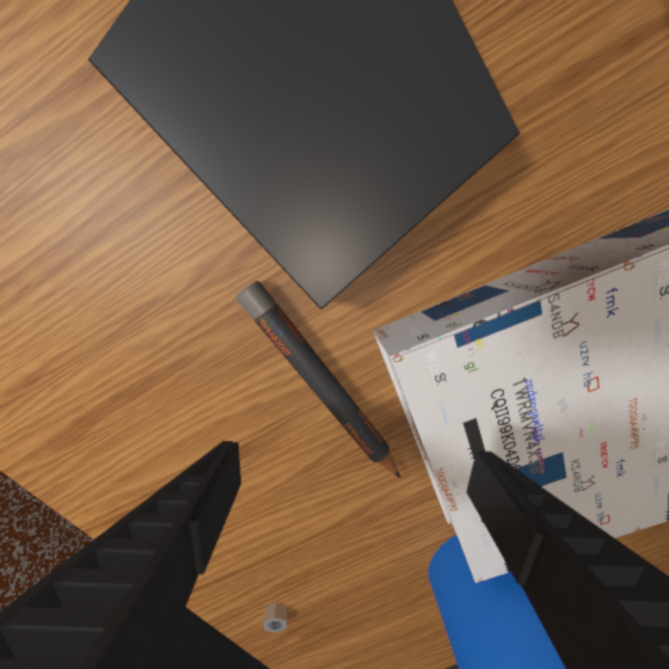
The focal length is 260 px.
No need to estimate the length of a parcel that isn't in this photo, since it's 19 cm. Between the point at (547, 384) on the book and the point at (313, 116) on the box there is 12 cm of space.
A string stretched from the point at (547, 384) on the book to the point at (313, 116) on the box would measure 12 cm.
